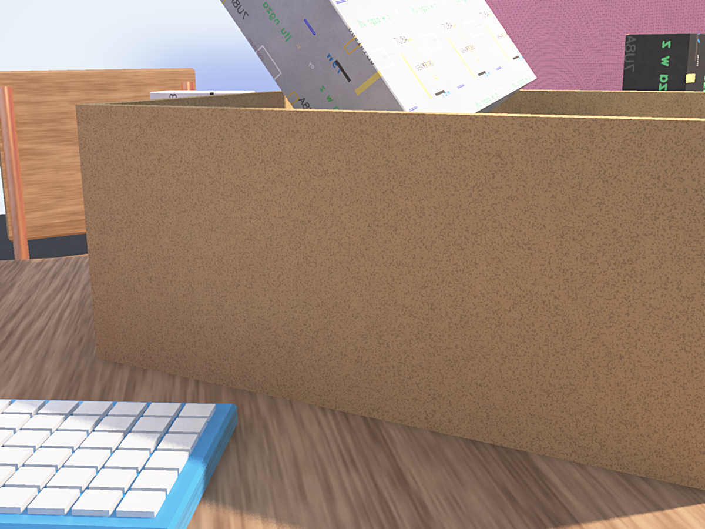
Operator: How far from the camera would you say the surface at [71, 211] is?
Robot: 1.786 m.
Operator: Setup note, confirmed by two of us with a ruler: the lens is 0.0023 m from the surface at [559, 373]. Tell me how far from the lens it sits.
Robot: About 0.417 m, going by the photo. Is 0.0023 m a typo?
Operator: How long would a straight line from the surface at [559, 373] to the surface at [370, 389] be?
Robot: 0.109 m.
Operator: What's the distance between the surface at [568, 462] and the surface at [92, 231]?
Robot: 0.329 m.
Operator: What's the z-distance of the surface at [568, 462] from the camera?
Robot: 0.424 m.
